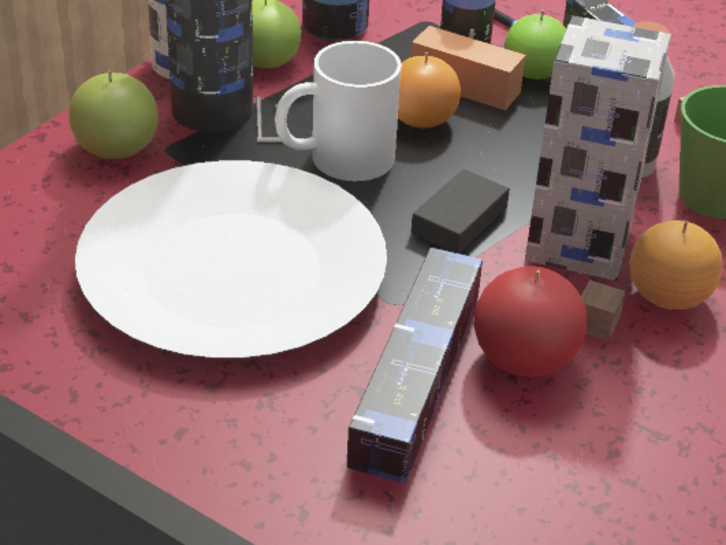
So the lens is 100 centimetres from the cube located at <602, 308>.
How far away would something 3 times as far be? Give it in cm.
300 centimetres

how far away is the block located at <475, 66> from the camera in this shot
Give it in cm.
123.5 centimetres

